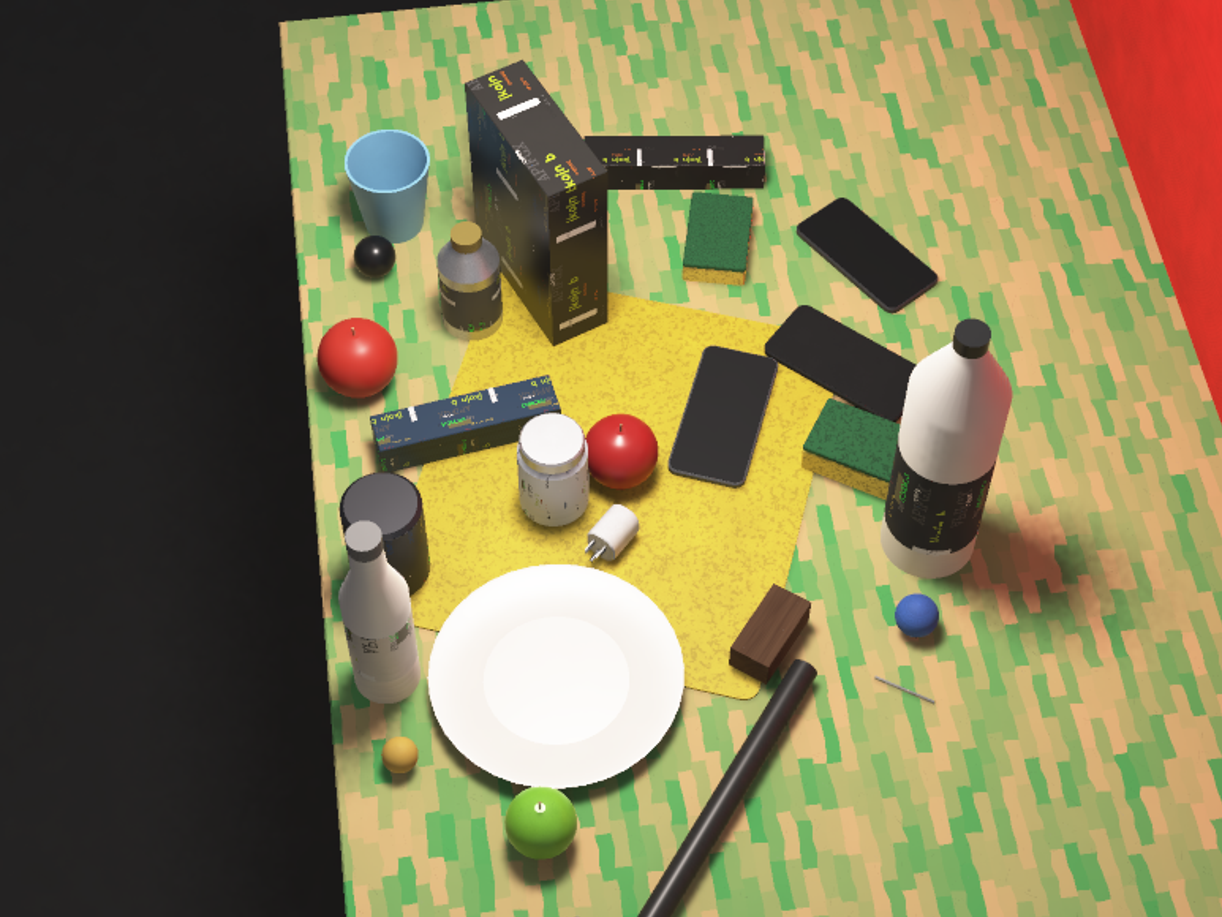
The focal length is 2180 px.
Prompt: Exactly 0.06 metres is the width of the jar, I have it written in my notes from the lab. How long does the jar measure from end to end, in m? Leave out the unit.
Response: 0.1

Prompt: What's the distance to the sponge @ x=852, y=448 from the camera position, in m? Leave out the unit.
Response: 1.94

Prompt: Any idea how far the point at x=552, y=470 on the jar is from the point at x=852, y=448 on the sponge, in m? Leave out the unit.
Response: 0.28

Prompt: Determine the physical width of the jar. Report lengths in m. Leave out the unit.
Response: 0.06

